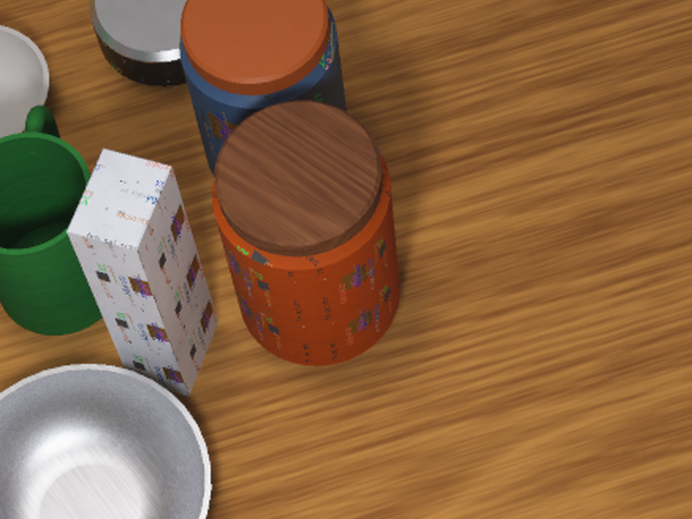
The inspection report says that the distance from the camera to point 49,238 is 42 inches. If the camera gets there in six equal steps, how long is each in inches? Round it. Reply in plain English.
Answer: It works out to 7 inches.
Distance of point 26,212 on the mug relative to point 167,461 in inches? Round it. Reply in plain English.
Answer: The direct distance between point 26,212 on the mug and point 167,461 works out to 7 inches.
